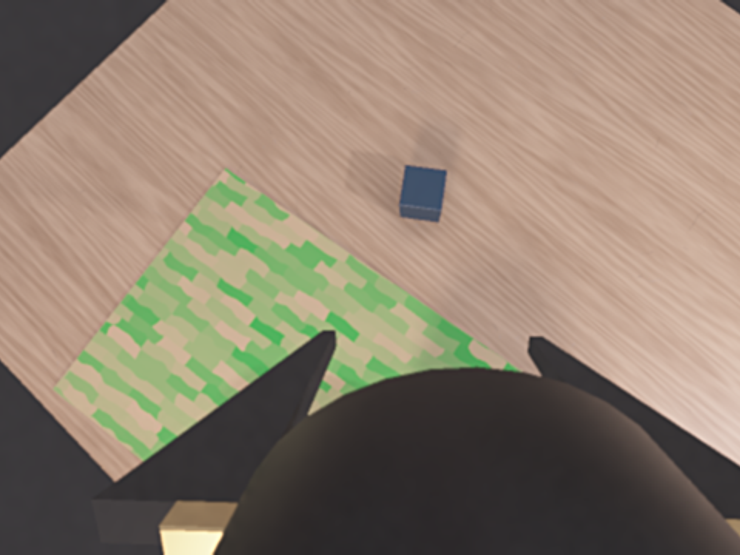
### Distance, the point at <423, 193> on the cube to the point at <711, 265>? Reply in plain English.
Approximately 22.8 centimeters.

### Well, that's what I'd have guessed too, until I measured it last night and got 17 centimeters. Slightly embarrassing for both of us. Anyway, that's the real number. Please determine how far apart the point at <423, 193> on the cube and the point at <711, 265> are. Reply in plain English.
Straight line: 17 centimeters.

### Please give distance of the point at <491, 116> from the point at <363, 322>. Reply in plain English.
14.7 centimeters

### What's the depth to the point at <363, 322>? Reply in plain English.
The depth is 21.8 centimeters.

